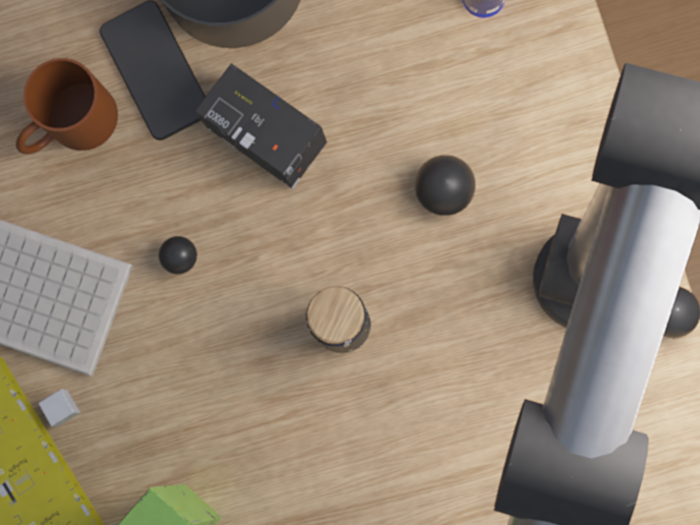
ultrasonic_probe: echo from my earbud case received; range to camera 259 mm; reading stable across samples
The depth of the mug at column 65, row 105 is 1618 mm.
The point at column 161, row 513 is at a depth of 1361 mm.
